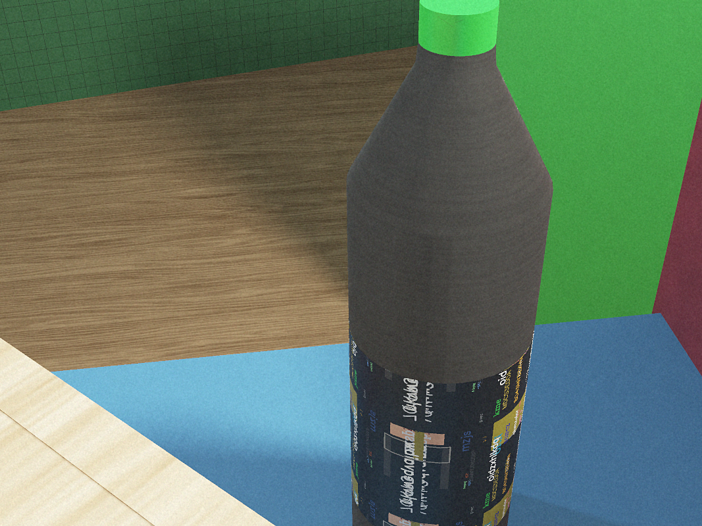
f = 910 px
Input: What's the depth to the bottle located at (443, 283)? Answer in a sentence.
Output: In camera coordinates, the bottle located at (443, 283) has a depth of 0.369 metres.
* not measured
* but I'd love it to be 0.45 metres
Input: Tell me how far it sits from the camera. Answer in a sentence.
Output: Relative to the camera, the bottle located at (443, 283) sits at a depth of 0.369 metres.
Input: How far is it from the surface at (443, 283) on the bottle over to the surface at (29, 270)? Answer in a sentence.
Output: The segment joining the surface at (443, 283) on the bottle and the surface at (29, 270) has a length of 1.854 metres.
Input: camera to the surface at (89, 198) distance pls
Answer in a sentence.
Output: The surface at (89, 198) has a depth from the camera of 2.308 metres.
